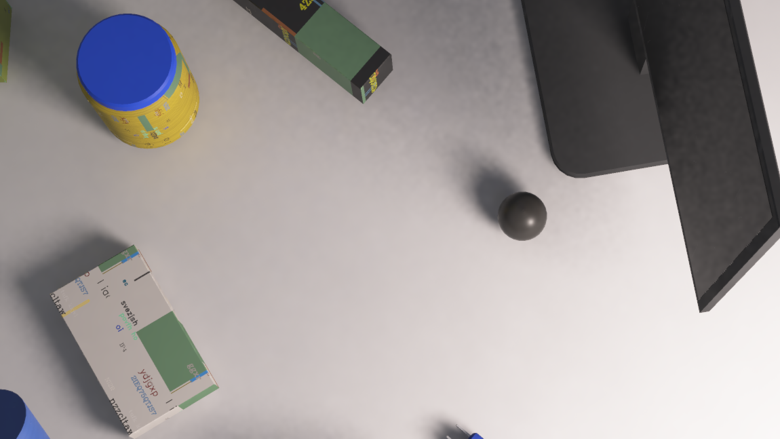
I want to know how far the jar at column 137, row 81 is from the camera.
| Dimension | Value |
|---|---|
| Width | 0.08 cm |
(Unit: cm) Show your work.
0.08 cm can't be right, so I'll go by the picture.
True size ≈ 8.5 cm
Endpoints: (94, 109), (180, 52)
Apparent size = √((180 − 94)² + (109 − 52)²) = 103 px
Focal length ≈ 1640 px
Depth = focal length × true size ÷ apparent size = 1640 × 8.5 ÷ 103 = 135.3 cm
